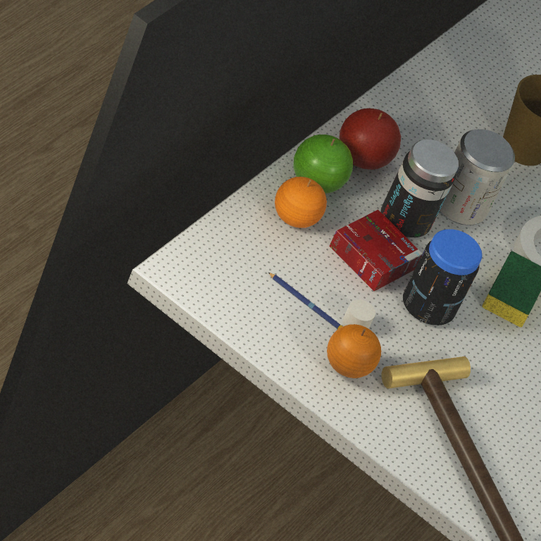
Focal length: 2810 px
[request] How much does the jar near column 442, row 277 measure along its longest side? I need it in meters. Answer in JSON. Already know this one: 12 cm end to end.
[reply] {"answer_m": 0.12}
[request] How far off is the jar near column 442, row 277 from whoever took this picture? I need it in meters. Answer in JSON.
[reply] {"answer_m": 3.36}
